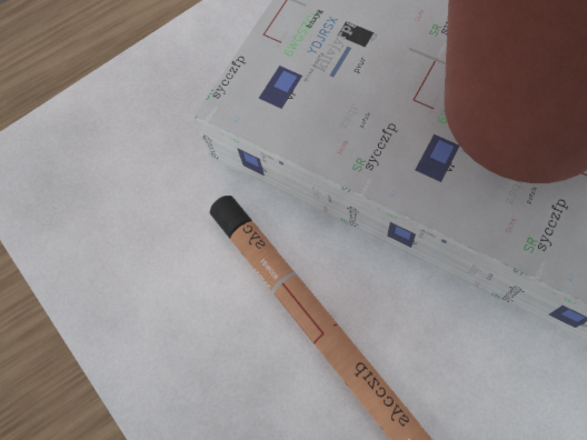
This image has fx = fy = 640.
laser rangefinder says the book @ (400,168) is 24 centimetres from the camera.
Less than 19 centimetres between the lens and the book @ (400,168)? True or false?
false
